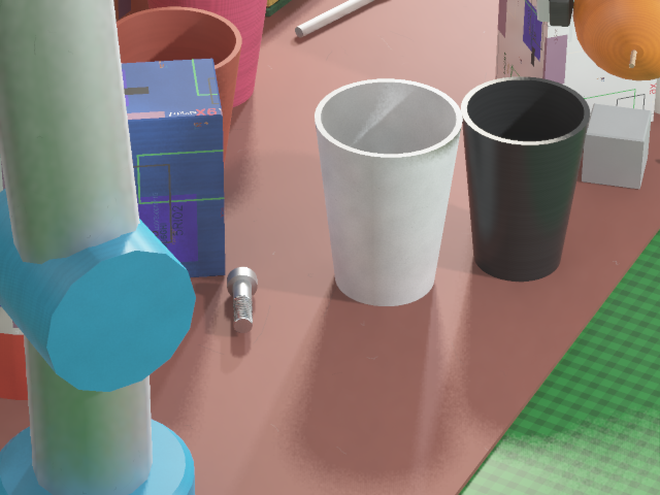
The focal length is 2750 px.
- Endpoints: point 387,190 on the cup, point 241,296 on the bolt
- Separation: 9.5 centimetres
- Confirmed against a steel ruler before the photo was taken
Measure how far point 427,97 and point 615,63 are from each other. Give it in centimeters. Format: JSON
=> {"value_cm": 14.7}
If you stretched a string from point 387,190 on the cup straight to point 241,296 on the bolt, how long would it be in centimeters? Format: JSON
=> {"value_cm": 9.5}
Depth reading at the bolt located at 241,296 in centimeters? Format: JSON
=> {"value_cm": 135.8}
